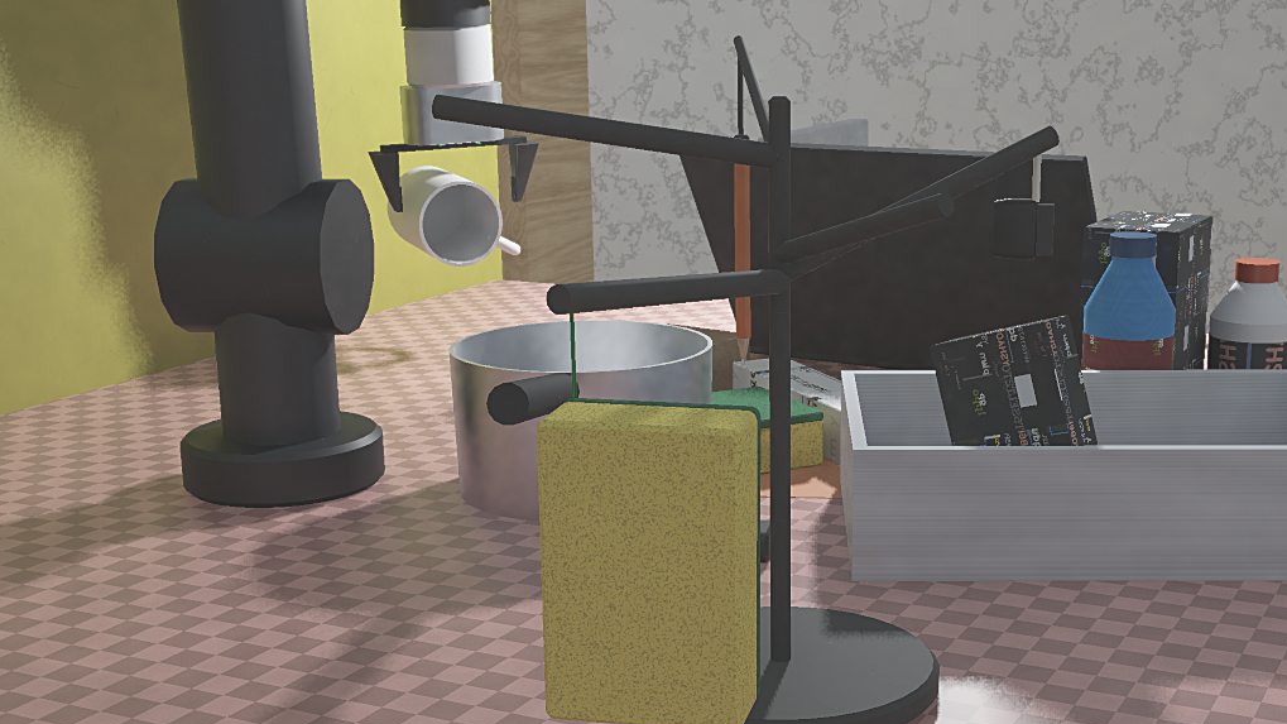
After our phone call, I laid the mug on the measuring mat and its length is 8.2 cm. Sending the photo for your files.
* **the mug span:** 8.2 cm
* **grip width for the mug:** 5.6 cm
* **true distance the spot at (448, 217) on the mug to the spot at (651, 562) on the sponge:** 76.7 cm
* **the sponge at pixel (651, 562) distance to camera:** 46.9 cm
